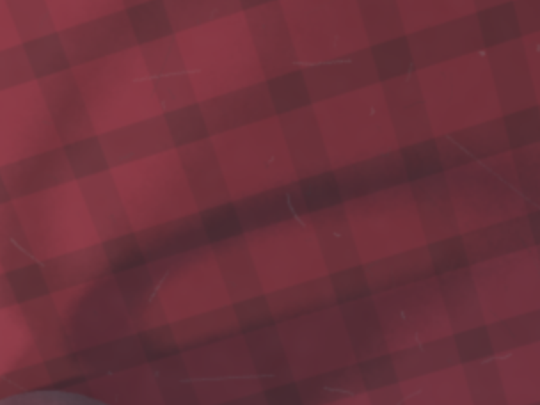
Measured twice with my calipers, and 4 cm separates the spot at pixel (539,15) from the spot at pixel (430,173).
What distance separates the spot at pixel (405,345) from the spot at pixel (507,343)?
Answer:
2.4 cm
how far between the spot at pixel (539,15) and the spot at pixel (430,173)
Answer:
4 cm
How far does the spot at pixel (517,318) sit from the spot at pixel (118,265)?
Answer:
9.2 cm
